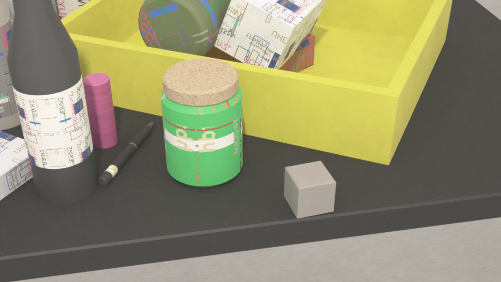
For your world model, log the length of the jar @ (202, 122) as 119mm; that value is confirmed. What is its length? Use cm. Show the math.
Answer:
True size ≈ 11.9 cm, as given
There's nothing to calculate: the length is 11.9 cm.
